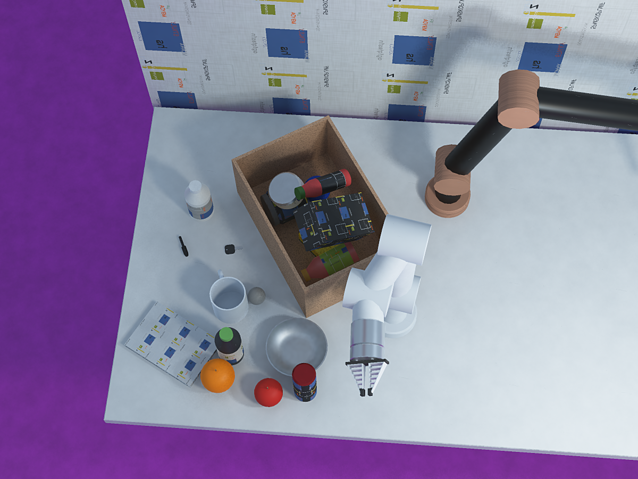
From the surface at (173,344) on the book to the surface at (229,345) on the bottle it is 0.2 meters.
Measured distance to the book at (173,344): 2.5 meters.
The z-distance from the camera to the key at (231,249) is 2.6 meters.
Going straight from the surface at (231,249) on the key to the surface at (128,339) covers 0.3 meters.
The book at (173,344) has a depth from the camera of 2.5 meters.
